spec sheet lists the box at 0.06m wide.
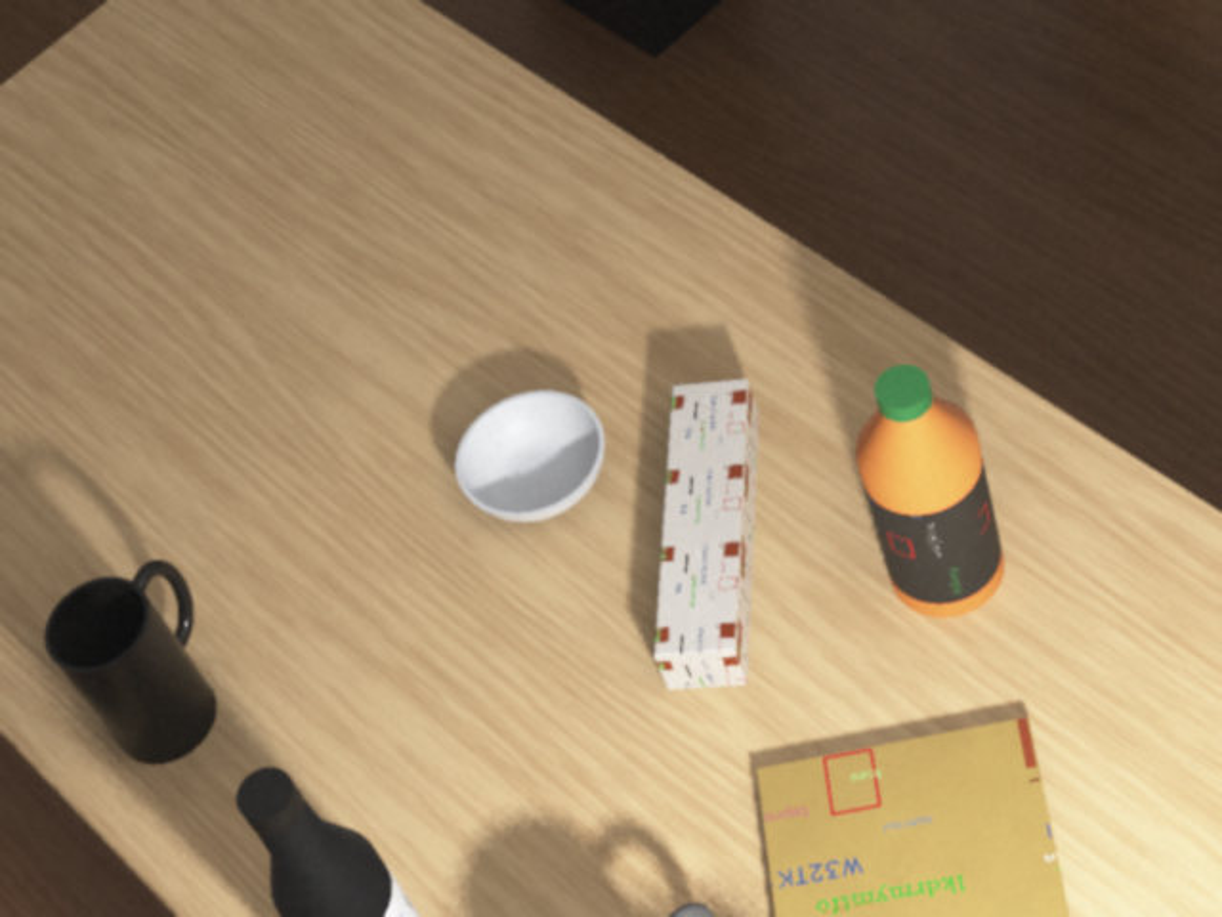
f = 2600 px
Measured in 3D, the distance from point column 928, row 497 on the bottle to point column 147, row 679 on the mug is 0.52m.
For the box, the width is 0.06m.
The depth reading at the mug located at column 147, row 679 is 1.69m.
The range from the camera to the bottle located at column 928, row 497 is 1.57m.
